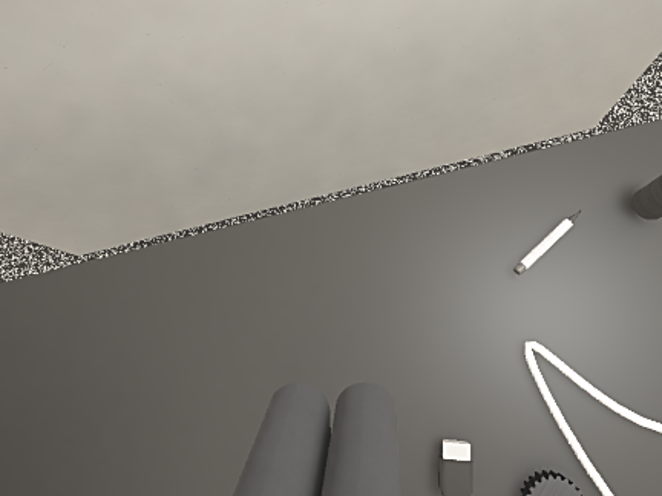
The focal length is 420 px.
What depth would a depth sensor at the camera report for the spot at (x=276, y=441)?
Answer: 2.7 in
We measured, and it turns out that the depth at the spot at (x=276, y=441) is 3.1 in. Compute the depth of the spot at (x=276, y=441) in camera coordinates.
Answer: 3.1 in
